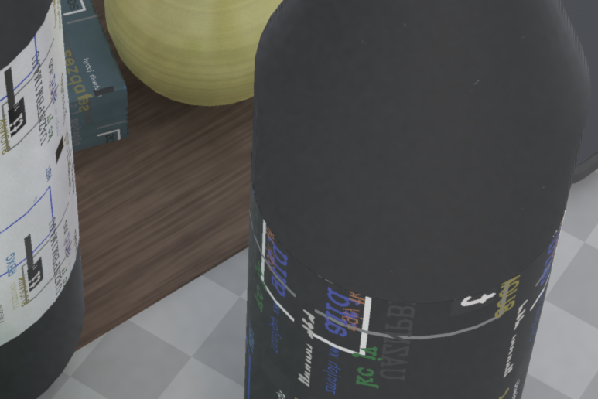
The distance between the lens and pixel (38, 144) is 56 centimetres.
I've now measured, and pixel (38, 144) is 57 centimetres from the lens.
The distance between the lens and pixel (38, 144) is 57 centimetres.
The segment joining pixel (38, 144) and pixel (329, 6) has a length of 13.1 centimetres.
